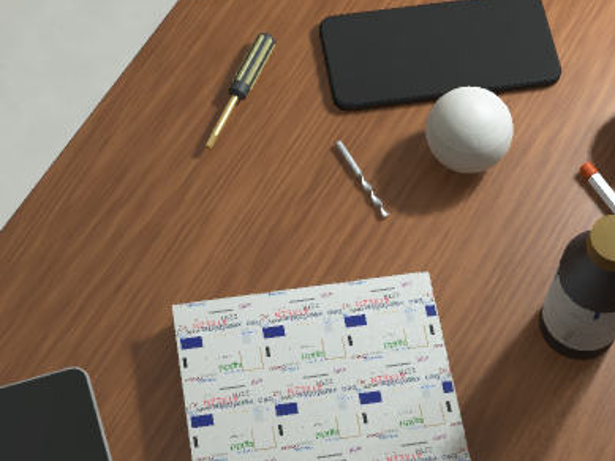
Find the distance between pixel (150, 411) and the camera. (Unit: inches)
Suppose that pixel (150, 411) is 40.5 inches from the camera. 40.5 inches
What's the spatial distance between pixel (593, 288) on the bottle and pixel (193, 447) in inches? 10.9 inches
